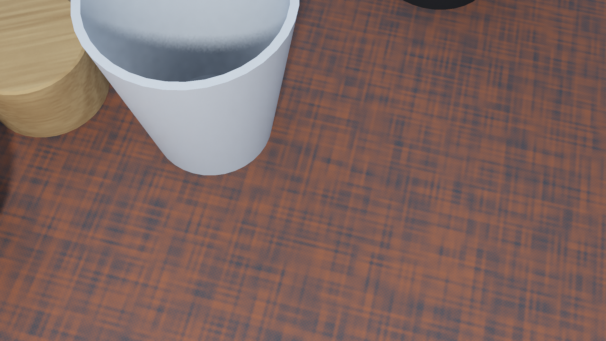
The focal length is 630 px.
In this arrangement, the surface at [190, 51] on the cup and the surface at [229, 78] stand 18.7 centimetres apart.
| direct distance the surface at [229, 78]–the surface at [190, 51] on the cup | 18.7 centimetres. |
